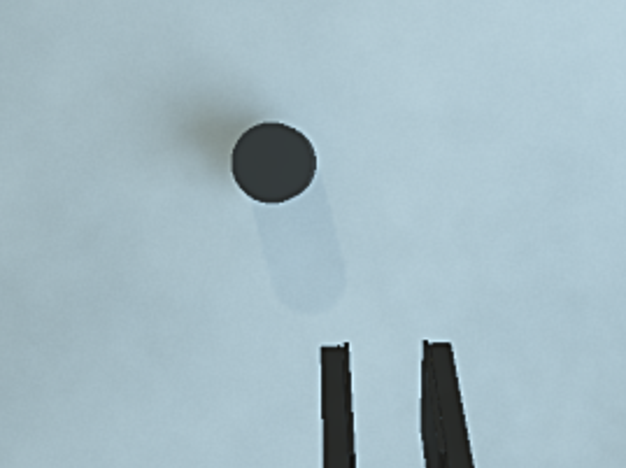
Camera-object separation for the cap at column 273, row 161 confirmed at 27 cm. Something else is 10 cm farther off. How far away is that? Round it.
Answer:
37 cm.
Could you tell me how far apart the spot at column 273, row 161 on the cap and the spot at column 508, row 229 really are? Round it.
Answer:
7 cm.
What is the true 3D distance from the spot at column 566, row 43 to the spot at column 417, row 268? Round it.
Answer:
7 cm.
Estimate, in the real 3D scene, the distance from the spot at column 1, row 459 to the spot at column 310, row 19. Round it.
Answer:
14 cm.
